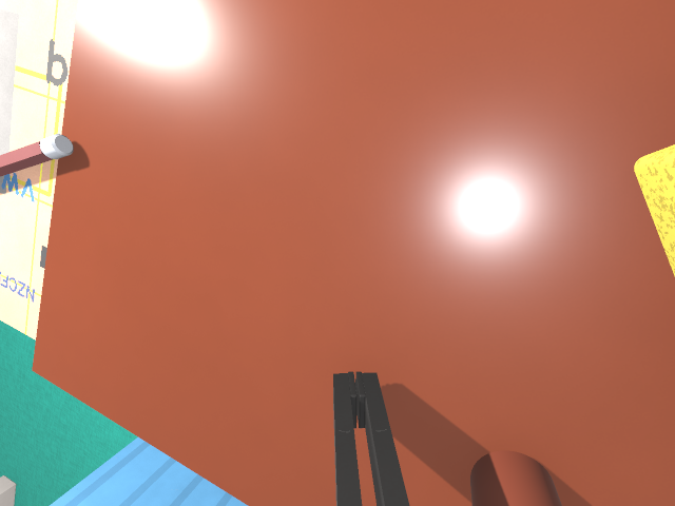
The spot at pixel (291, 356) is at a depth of 15.3 cm.
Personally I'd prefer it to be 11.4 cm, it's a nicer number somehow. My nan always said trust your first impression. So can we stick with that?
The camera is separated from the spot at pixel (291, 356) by 15.3 cm.
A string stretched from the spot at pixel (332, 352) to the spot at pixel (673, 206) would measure 11.9 cm.
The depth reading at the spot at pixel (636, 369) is 11.5 cm.
